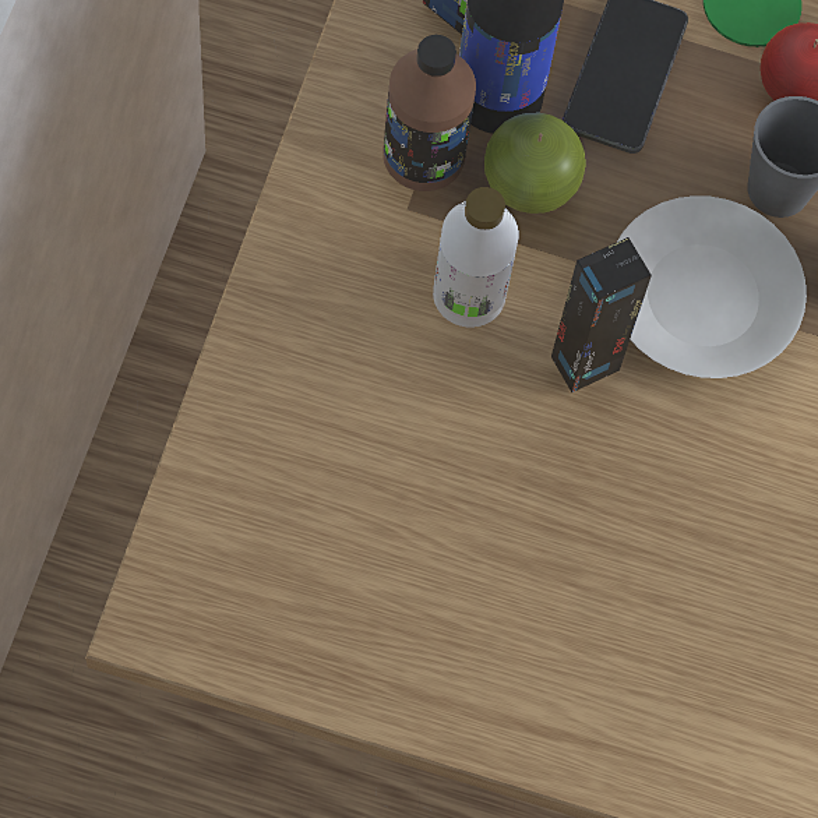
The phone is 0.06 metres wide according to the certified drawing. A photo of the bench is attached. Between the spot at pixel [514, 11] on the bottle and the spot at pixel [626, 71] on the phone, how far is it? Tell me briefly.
0.19 metres
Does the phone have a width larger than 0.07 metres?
No.
